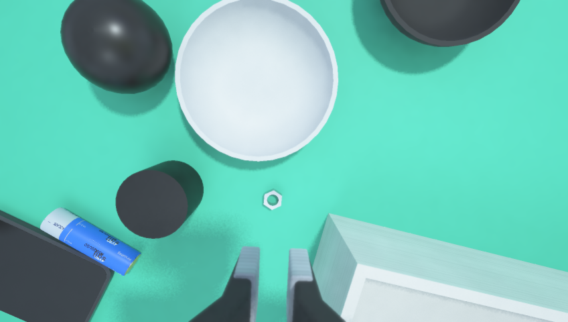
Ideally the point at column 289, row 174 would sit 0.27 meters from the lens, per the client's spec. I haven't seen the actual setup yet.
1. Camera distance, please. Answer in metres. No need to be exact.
0.21
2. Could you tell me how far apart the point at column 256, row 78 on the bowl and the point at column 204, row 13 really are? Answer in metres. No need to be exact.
0.05
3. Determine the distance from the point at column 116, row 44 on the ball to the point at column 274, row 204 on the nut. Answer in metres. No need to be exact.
0.14
